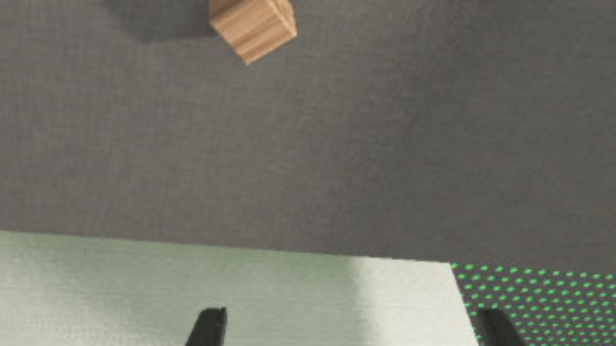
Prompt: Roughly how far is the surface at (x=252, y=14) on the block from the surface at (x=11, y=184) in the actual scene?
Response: Around 21.3 centimeters.

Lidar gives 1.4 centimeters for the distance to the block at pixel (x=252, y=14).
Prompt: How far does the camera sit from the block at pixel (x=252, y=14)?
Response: 1.4 centimeters can't be right. It looks like about 26 centimeters.

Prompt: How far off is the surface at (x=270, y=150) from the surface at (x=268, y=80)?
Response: Around 5.8 centimeters.

